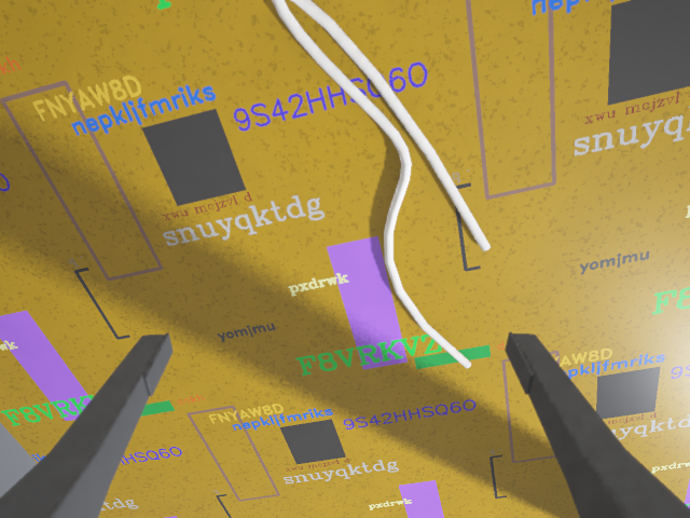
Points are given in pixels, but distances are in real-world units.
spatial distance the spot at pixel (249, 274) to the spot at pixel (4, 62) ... 14.7 cm.
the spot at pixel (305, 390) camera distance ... 29.9 cm.
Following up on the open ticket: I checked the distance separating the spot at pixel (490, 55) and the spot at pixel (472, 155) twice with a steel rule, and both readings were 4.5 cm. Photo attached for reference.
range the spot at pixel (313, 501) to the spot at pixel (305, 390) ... 12.2 cm.
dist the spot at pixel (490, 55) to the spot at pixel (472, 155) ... 4.5 cm.
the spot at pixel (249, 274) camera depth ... 25.9 cm.
